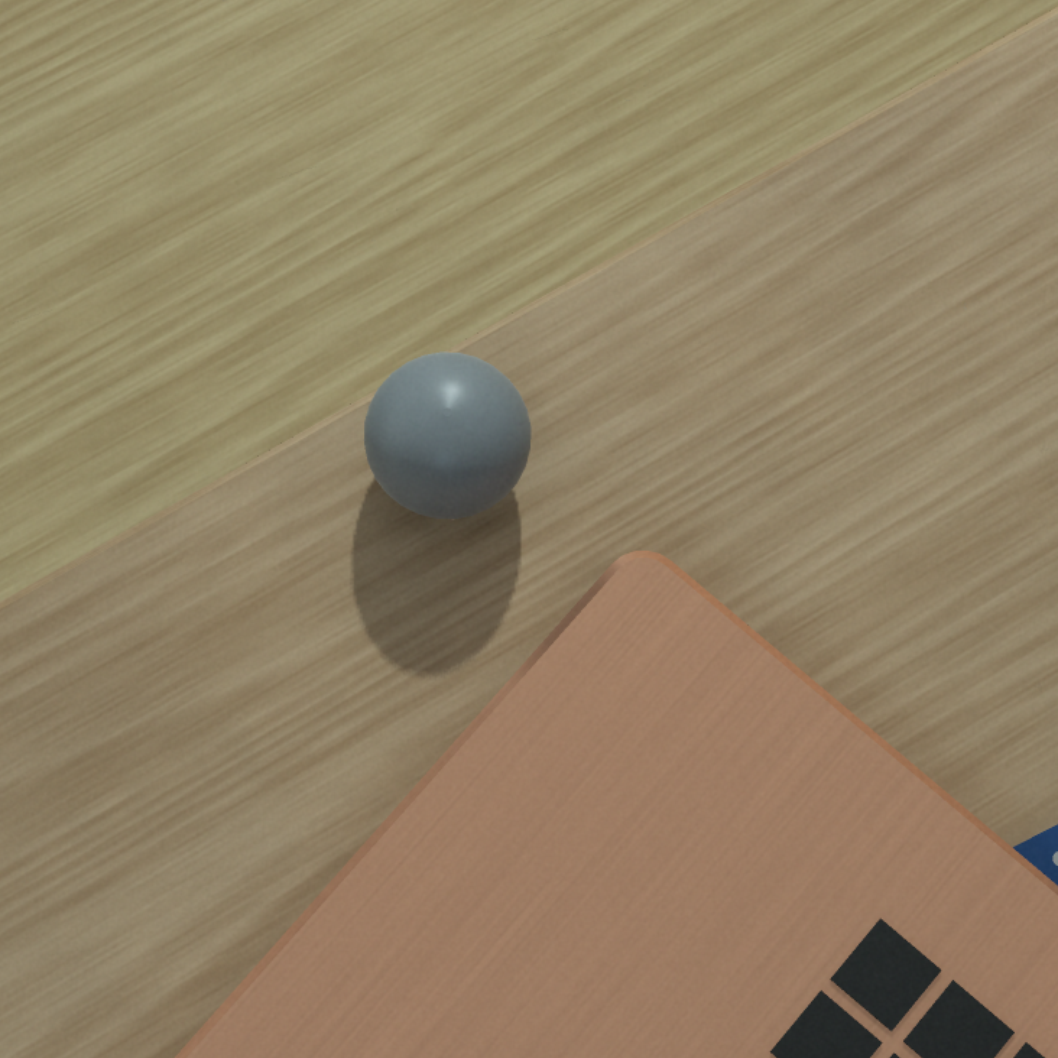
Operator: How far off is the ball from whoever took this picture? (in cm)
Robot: 56 centimeters
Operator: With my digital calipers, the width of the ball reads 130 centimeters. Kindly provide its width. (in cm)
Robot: About 3.3 centimeters, going by the photo. Is 130 centimeters a typo?
